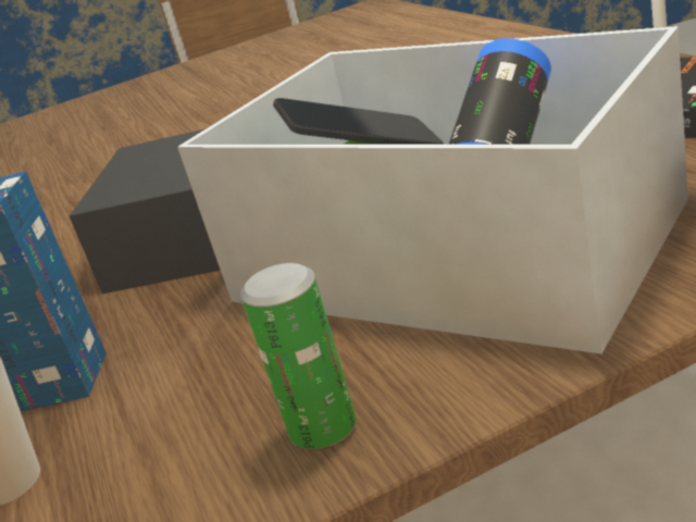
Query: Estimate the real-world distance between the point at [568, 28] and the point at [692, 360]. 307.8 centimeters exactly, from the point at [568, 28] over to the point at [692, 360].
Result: 307.8 centimeters.
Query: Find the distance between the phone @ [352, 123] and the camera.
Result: 71.3 centimeters.
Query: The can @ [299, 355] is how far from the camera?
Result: 51.9 centimeters.
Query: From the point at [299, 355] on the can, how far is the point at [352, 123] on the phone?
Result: 26.1 centimeters.
